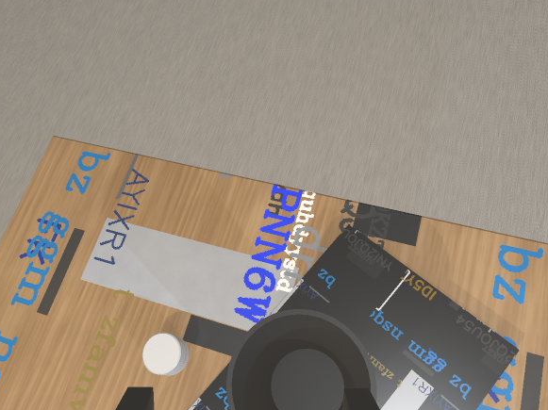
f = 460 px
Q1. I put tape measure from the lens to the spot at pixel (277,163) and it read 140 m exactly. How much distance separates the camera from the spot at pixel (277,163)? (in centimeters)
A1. I think there's been a mix-up: it looks like 137.9 centimeters, not 140 m.

